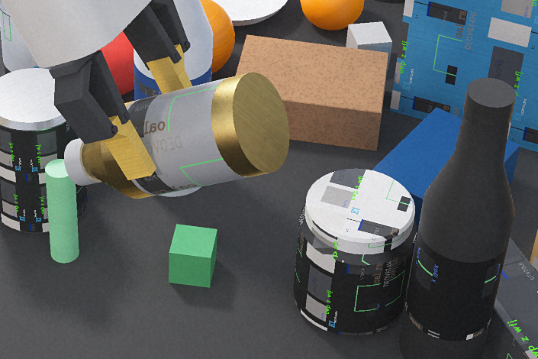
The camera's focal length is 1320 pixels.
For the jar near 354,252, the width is 8 cm.
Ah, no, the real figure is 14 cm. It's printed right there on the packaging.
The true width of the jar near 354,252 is 14 cm.
